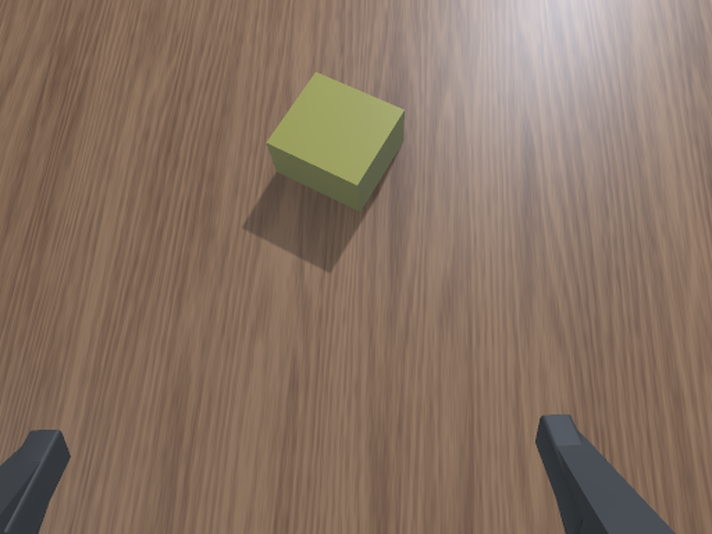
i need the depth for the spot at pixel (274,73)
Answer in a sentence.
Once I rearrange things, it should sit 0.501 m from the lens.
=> Relative to the camera, the spot at pixel (274,73) sits at a depth of 0.4 m.
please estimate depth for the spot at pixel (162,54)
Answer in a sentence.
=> The spot at pixel (162,54) has a depth from the camera of 0.411 m.
